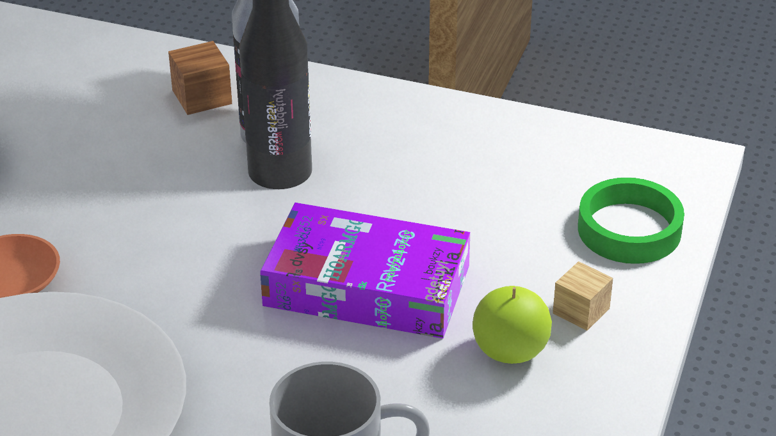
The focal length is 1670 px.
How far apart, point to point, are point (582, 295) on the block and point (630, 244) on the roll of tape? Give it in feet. about 0.3 feet
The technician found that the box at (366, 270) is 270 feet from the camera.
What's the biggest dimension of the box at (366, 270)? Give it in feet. about 0.5 feet
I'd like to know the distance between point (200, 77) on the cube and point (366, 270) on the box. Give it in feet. about 1.1 feet
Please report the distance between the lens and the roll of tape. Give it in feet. about 4.8 feet
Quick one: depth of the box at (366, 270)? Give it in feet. 270 feet can't be right. It looks like about 4.6 feet.
